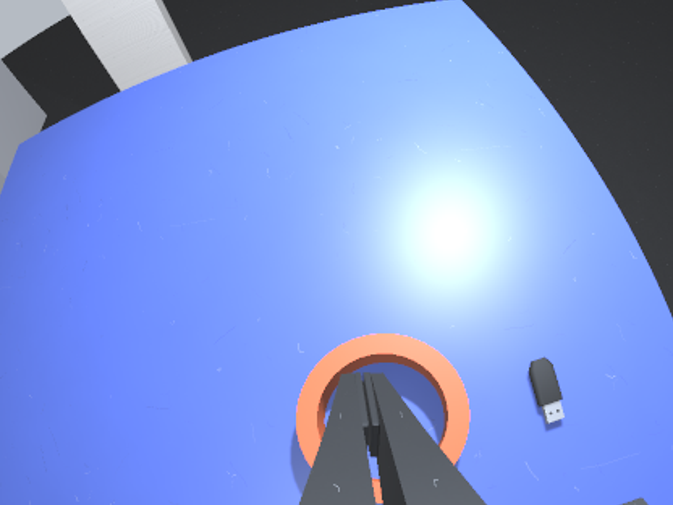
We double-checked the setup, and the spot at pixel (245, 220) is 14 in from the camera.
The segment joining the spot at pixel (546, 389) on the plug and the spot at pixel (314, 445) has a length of 6.2 in.
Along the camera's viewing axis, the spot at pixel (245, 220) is 14 in out.
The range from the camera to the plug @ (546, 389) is 9.4 in.
